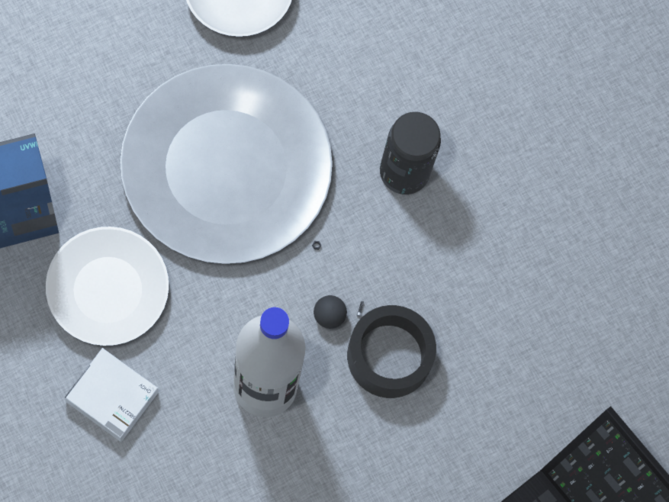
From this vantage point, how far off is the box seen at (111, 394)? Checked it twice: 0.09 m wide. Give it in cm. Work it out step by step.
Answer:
Actual span = 9.0 cm (your figure)
Endpoints: (83, 374), (140, 416)
Apparent span = sqrt((140 - 83)^2 + (416 - 374)^2) = 71 px
Focal length ≈ 1920 px
Distance from the camera = focal length * actual span / apparent span = 1920 * 9.0 / 71 = 243.4 cm
